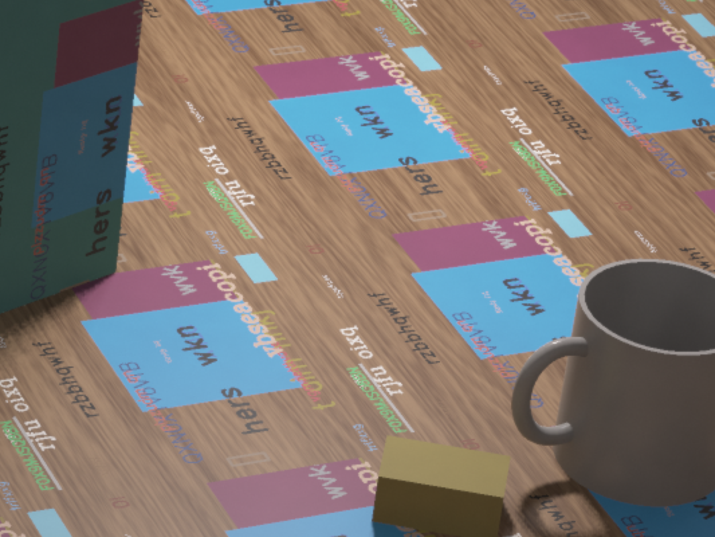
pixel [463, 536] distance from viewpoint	2m
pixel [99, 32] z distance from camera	2.08m
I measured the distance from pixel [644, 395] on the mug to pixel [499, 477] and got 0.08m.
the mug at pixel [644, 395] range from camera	1.89m
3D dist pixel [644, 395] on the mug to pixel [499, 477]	0.08m
